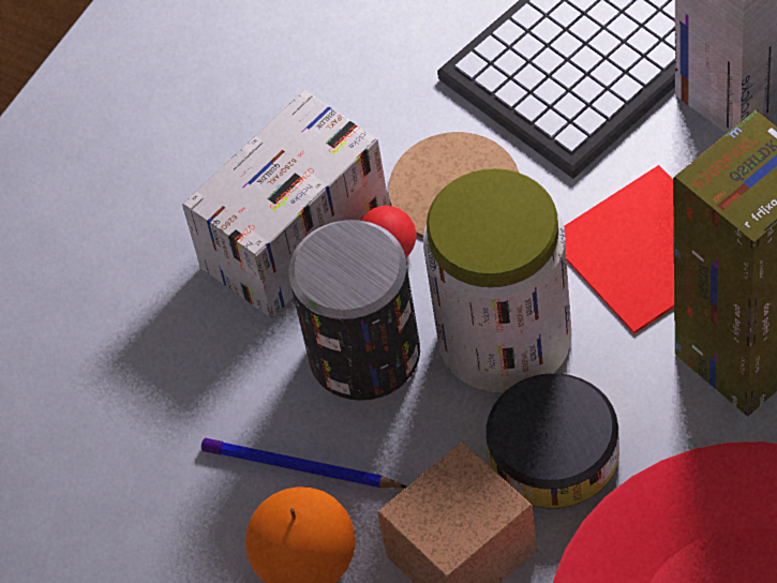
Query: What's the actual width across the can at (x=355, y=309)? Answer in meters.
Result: approx. 0.07 meters
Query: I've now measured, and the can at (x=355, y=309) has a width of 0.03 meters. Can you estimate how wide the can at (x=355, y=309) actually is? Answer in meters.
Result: 0.03 meters
